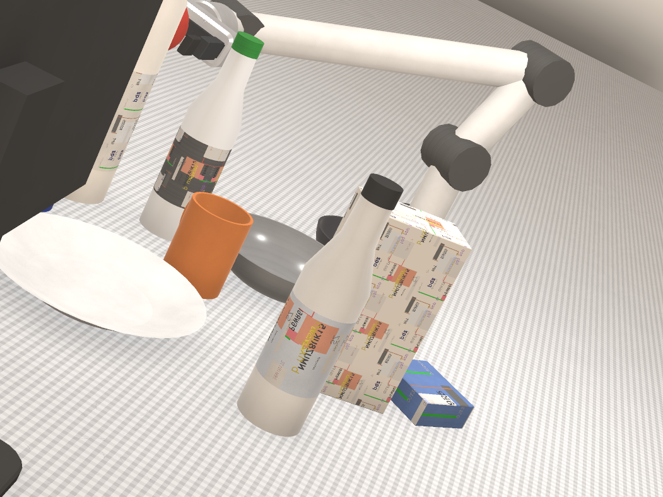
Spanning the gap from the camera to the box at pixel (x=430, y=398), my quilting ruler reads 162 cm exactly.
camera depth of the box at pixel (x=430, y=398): 162 cm
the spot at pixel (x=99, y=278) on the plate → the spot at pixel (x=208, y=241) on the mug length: 15.3 cm
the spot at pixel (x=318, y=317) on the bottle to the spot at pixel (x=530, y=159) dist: 234.1 cm
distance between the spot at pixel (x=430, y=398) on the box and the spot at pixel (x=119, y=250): 44.1 cm
